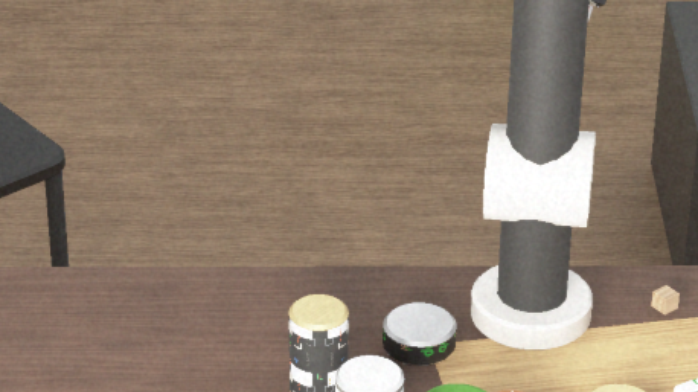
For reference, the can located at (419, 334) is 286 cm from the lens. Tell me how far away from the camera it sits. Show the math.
Depth ≈ 286.0 cm, as given
Answer: 286.0 cm
